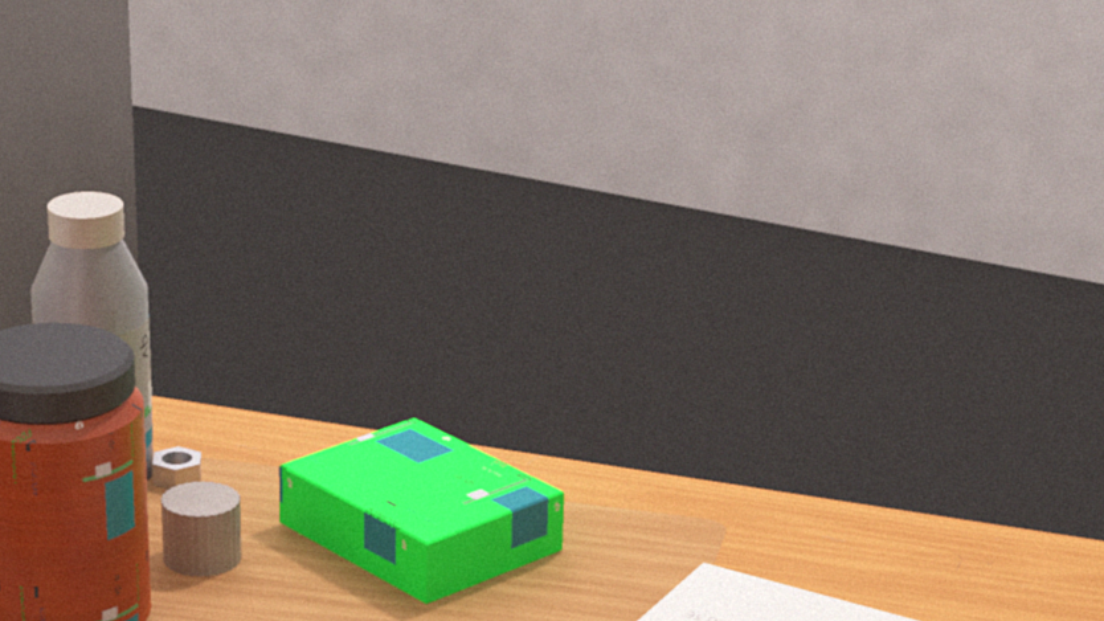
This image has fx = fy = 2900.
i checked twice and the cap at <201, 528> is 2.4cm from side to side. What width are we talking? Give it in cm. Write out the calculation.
Real size ≈ 2.4 cm (your figure)
There's nothing to calculate: the width is 2.4 cm.
